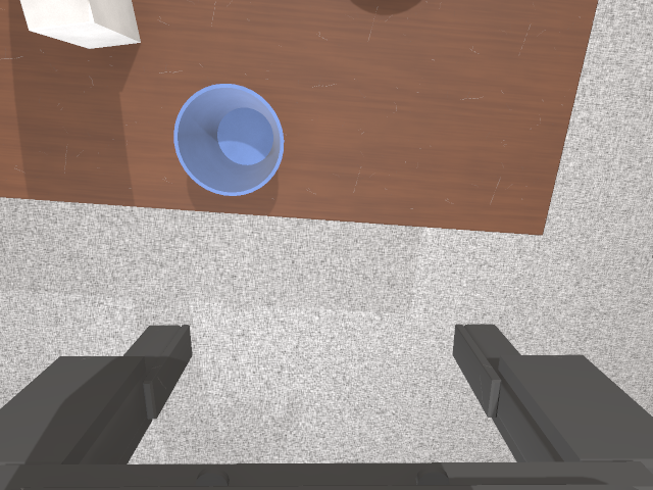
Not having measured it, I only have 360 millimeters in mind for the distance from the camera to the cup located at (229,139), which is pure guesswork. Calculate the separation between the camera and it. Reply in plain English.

Close to 429 millimeters.

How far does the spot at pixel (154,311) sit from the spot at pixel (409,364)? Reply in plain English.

approx 929 millimeters

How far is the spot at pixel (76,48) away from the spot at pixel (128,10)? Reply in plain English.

Somewhere around 69 millimeters.

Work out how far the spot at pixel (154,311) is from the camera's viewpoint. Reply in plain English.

It's 1455 millimeters away.

